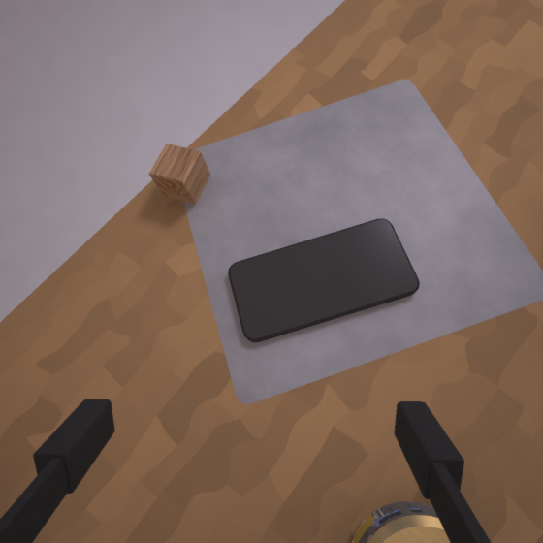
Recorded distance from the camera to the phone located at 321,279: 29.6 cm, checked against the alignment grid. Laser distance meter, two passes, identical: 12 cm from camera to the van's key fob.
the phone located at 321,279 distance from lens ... 29.6 cm
